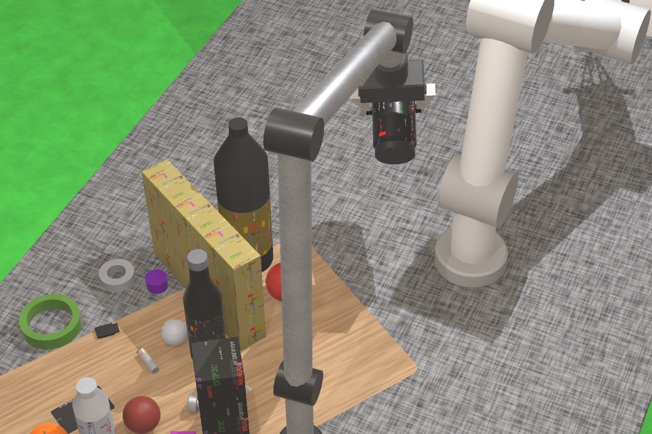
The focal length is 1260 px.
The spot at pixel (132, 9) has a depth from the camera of 4.01 metres.
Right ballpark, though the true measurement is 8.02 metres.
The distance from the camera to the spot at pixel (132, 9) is 8.02 metres.
